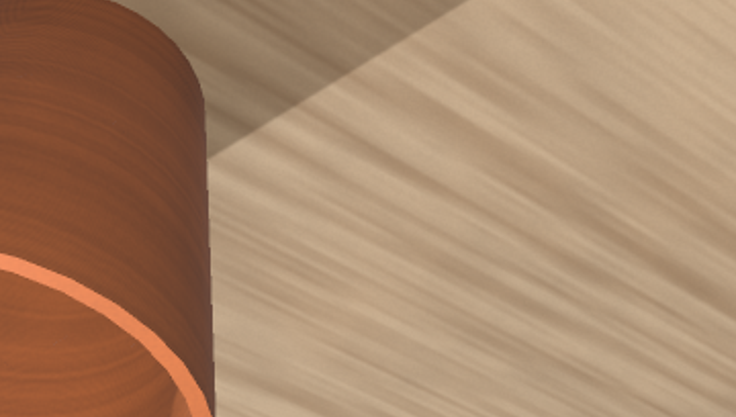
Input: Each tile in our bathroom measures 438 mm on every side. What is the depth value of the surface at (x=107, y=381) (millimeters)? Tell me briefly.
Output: The camera depth at the surface at (x=107, y=381) is 222 mm.
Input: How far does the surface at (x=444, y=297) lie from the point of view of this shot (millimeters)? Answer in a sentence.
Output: The surface at (x=444, y=297) has a depth from the camera of 284 mm.
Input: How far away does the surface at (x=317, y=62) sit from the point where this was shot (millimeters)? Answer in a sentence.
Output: The distance between the lens and the surface at (x=317, y=62) is 235 mm.
